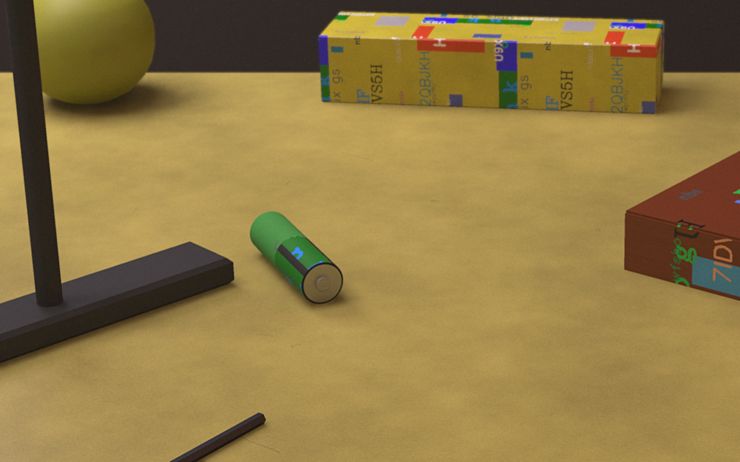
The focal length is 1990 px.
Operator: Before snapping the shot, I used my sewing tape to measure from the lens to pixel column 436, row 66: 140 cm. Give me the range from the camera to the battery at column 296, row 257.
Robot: 109.9 cm.
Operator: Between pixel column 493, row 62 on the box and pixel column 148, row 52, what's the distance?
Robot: It comes to 24.8 cm.
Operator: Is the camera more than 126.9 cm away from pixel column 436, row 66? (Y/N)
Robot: Y
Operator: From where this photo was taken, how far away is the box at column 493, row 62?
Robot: That's 139 cm.
